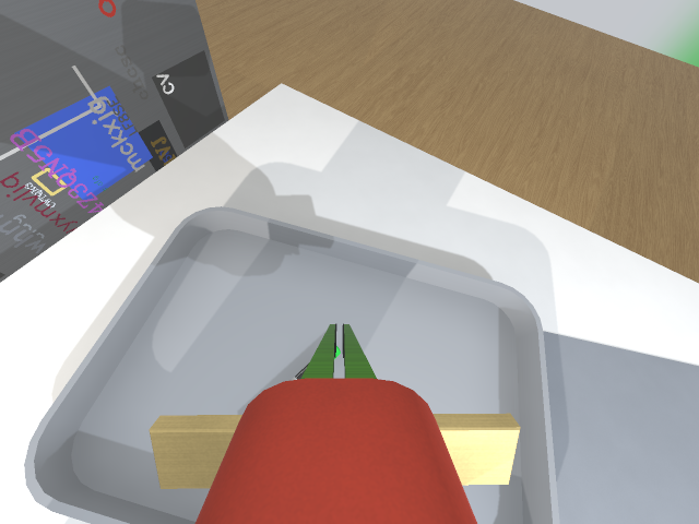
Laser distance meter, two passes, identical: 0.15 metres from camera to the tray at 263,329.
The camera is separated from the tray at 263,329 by 0.15 metres.
